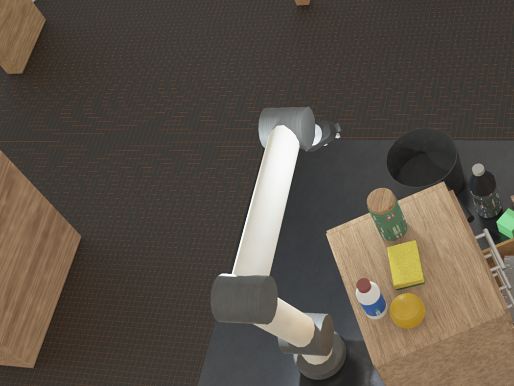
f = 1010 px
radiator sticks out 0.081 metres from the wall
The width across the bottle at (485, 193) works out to 0.07 metres.
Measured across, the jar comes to 0.07 metres.
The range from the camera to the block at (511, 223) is 2.65 metres.
